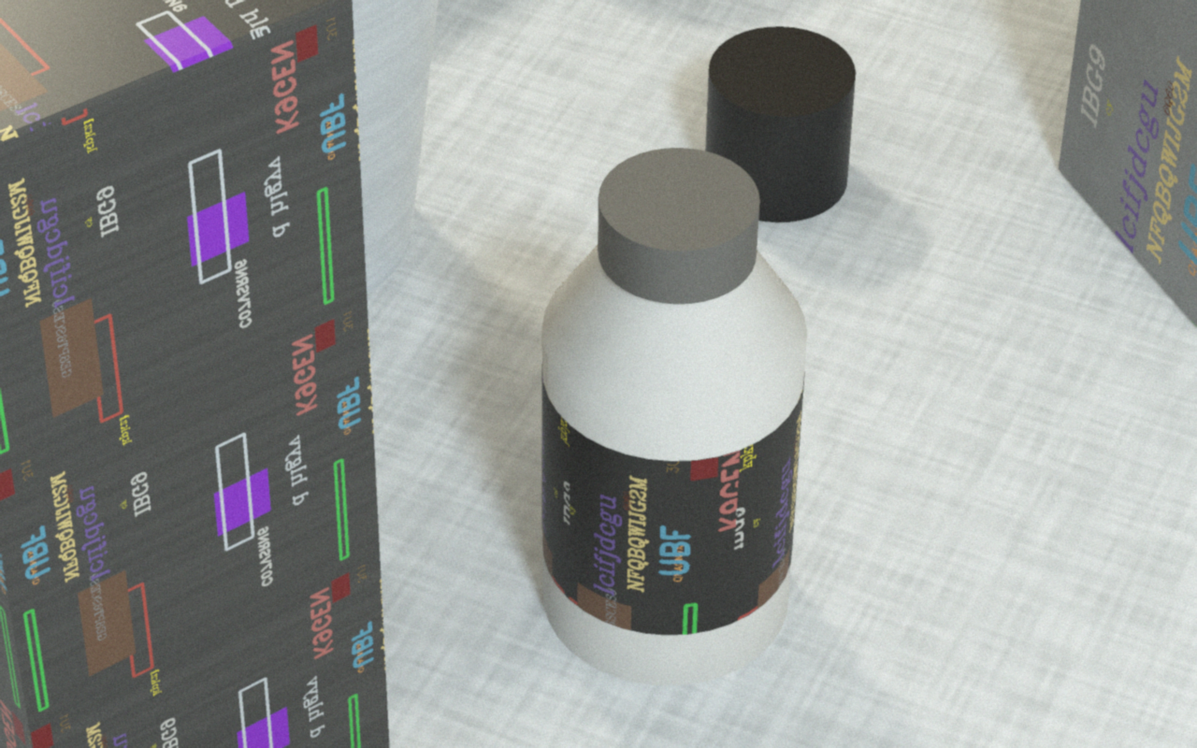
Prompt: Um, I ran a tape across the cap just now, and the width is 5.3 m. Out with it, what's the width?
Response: That 5.3 m doesn't fit this picture. I'd estimate 0.033 m.

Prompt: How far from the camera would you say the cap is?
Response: 0.759 m

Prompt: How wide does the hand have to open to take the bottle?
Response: 0.05 m

